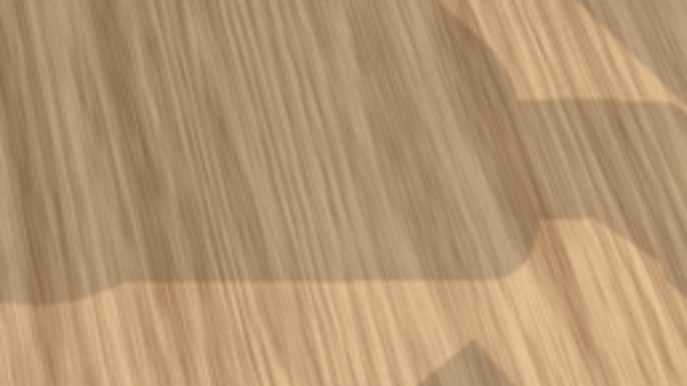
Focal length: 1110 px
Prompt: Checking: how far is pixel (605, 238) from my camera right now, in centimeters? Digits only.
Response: 16.8

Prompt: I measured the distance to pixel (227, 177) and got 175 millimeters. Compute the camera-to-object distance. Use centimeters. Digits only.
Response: 17.5

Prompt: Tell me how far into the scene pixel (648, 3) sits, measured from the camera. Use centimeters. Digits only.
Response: 18.3

